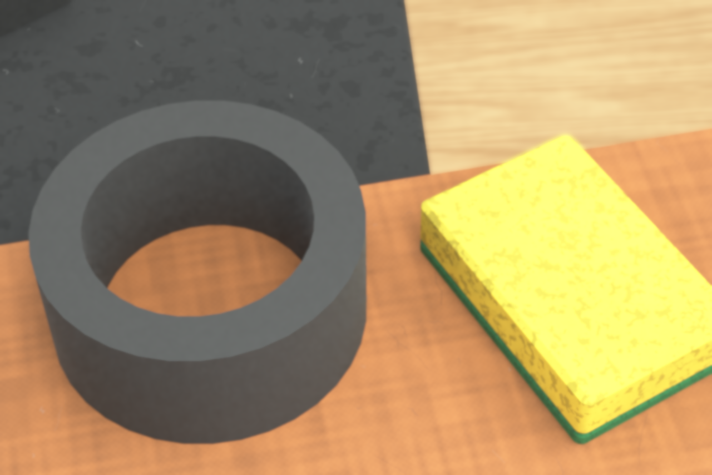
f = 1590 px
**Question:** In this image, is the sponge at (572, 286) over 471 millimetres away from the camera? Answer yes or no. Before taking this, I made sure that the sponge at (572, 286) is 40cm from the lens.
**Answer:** No

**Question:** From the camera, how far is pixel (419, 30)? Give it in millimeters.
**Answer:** The camera is separated from pixel (419, 30) by 1513 millimetres.

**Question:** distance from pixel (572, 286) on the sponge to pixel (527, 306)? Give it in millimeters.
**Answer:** The direct distance between pixel (572, 286) on the sponge and pixel (527, 306) works out to 13 millimetres.

